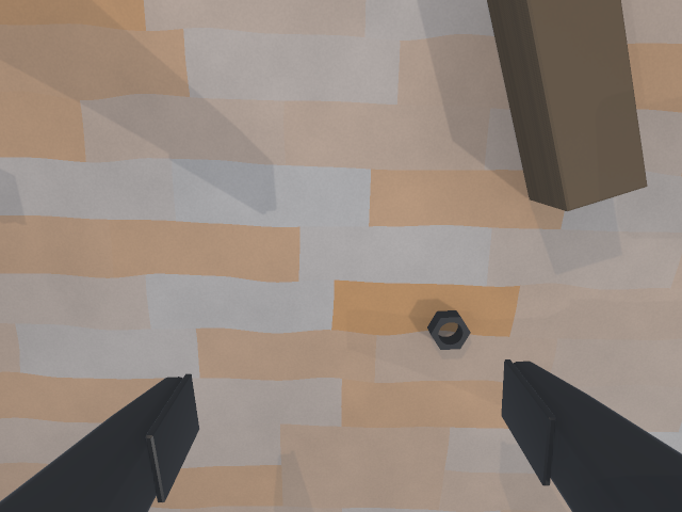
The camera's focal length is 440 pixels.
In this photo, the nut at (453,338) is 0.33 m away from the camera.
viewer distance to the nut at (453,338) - 0.33 m.
